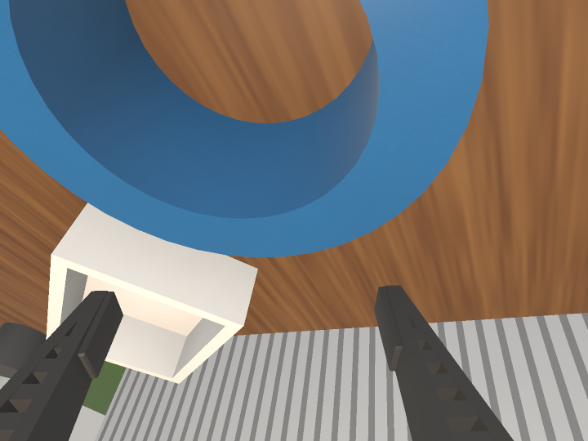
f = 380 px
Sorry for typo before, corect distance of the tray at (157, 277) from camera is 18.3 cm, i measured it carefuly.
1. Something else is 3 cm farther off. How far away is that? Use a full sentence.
That would be 21.3 cm.
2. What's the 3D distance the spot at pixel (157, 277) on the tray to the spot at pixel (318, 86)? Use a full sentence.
From the spot at pixel (157, 277) on the tray to the spot at pixel (318, 86) it is 11.7 cm.
